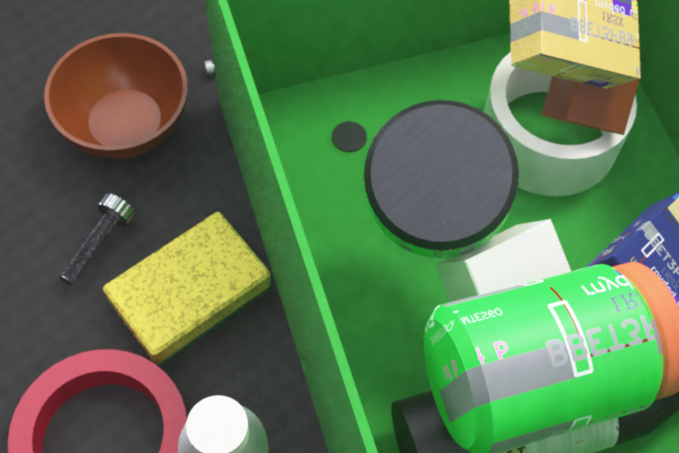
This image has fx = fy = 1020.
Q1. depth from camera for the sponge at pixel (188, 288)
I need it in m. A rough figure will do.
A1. 0.64

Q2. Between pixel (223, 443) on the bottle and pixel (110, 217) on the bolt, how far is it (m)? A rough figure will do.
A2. 0.22

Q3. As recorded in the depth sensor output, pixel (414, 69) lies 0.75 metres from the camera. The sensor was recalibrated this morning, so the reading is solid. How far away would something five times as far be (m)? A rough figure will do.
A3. 3.75

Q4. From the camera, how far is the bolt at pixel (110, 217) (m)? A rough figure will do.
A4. 0.67

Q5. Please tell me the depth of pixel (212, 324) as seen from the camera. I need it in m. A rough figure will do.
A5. 0.64

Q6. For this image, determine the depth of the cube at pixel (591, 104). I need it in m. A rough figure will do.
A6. 0.64

